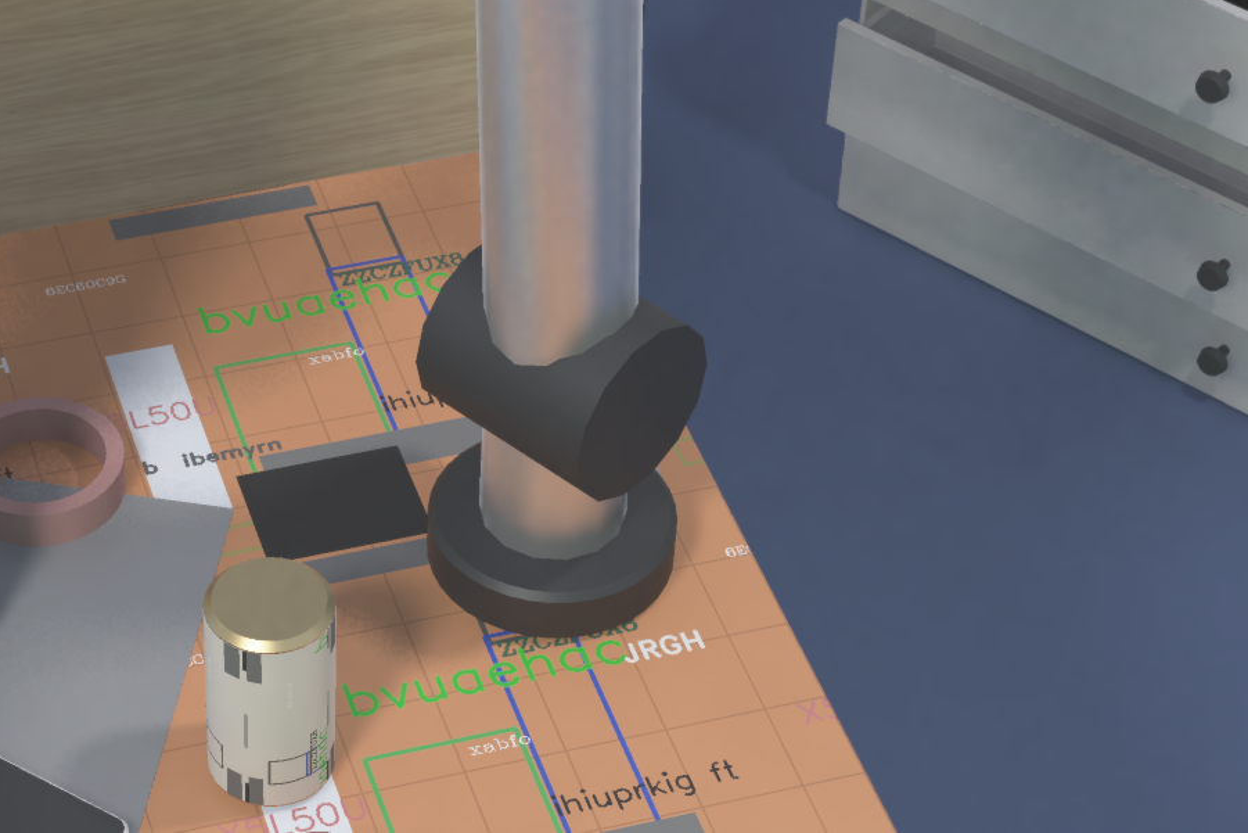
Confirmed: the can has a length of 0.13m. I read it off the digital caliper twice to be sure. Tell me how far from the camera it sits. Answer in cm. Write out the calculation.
Real span = 13.0 cm, as given
Opposite edges: (268, 557), (268, 805)
Apparent span = 805 − 557 = 248 px
Focal length ≈ 3610 px
Depth = focal length × real span ÷ apparent span = 3610 × 13.0 ÷ 248 = 189.2 cm
